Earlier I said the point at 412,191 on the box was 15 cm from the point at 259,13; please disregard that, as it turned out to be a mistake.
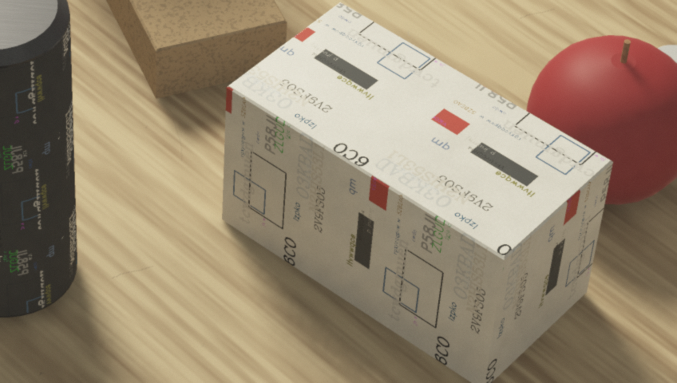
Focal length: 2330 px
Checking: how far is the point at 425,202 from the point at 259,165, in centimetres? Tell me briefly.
About 8 cm, straight-line.
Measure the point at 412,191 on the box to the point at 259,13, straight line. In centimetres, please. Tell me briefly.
Straight line: 16 cm.
